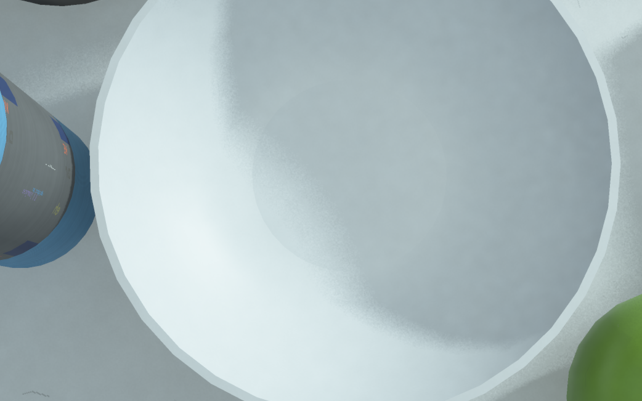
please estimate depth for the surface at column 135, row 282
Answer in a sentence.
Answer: The surface at column 135, row 282 is at a depth of 32.1 cm.
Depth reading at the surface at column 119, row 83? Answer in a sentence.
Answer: Relative to the camera, the surface at column 119, row 83 sits at a depth of 33 cm.
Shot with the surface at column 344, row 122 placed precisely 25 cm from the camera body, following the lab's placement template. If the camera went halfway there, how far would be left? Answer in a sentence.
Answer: It works out to 12.5 cm.
